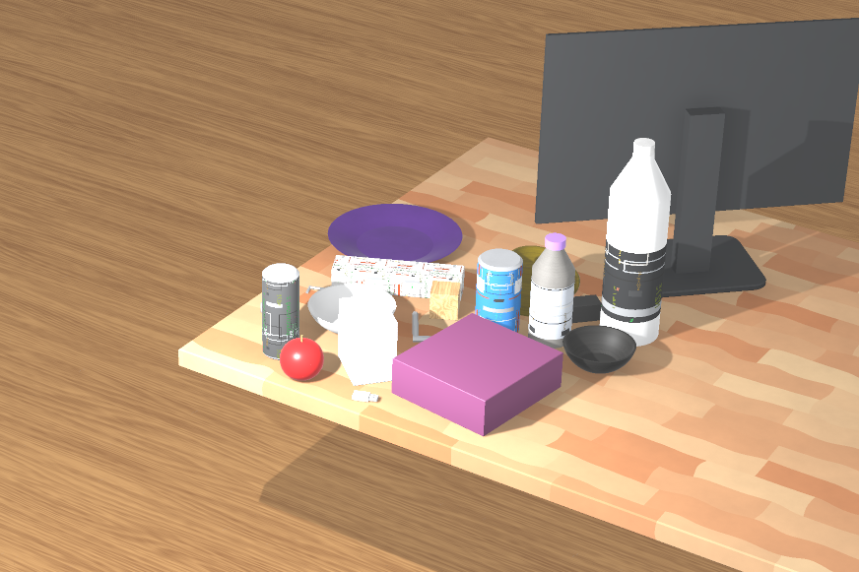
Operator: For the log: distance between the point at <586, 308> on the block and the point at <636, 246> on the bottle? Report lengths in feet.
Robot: 0.6ft.
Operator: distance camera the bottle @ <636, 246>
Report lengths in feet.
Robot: 10.1ft.
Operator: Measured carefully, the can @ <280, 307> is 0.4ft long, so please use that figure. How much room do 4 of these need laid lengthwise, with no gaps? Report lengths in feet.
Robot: 1.6ft.
